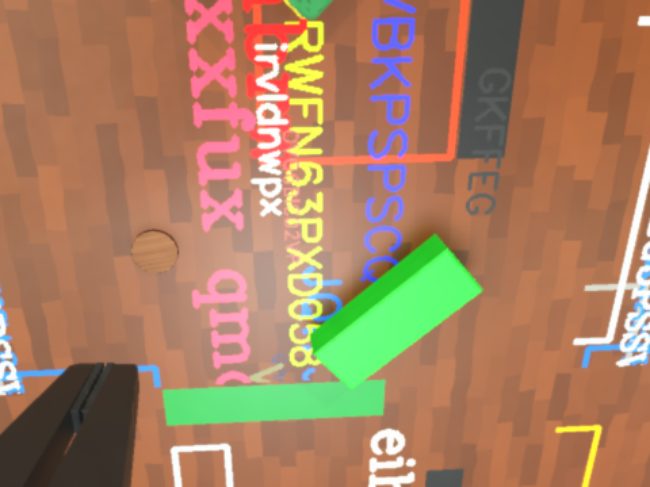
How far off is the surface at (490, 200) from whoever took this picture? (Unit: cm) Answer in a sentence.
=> The depth is 25.1 cm.
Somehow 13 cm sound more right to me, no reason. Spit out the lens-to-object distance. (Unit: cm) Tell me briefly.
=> 25.1 cm, roughly.
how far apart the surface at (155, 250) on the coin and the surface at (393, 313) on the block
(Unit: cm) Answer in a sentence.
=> That's roughly 10.6 cm.
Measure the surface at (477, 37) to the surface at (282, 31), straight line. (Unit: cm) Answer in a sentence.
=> My estimate is 7.6 cm.
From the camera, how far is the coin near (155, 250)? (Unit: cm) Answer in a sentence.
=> Its depth is about 24 cm.
